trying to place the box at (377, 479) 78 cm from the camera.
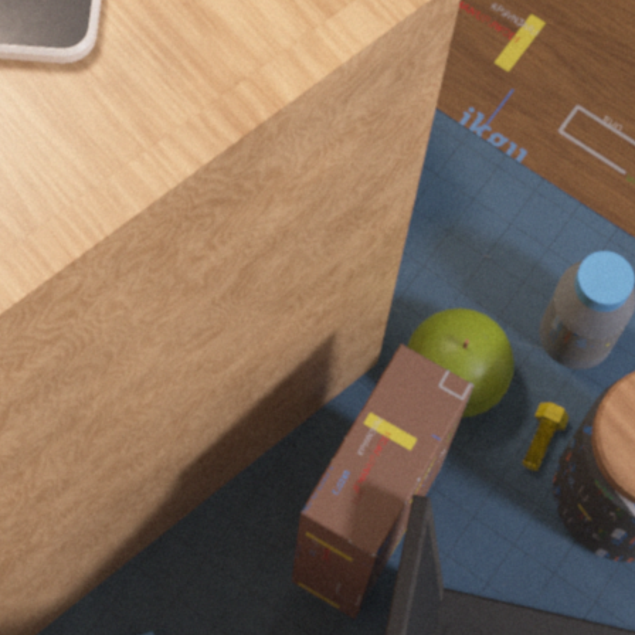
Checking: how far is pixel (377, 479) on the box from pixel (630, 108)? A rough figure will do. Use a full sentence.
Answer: Going straight from pixel (377, 479) on the box to pixel (630, 108) covers 126 cm.
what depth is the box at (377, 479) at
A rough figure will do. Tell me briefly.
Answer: The box at (377, 479) is at a depth of 87 cm.
